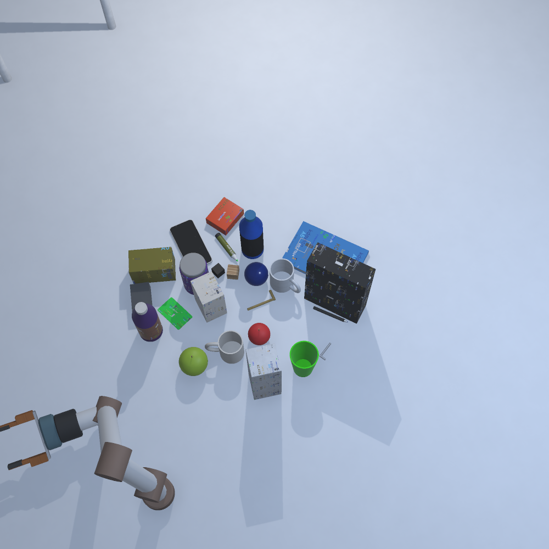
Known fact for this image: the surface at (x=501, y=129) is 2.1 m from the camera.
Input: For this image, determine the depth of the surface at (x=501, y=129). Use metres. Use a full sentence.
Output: Seen from the camera, the surface at (x=501, y=129) lies at a depth of 2.1 m.
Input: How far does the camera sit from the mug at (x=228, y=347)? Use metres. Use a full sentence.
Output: In camera coordinates, the mug at (x=228, y=347) has a depth of 1.84 m.
